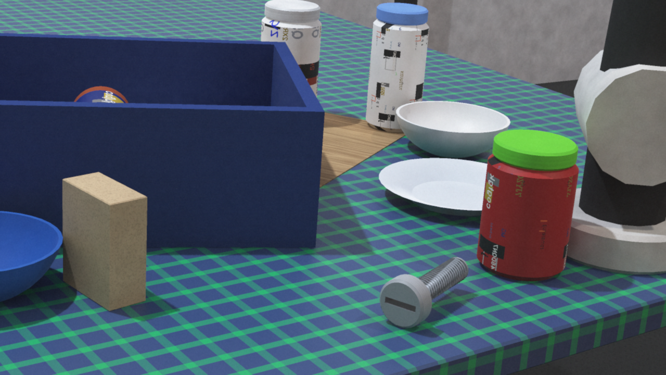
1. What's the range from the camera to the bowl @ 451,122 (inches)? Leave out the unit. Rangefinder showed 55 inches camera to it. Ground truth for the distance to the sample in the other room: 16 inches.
55
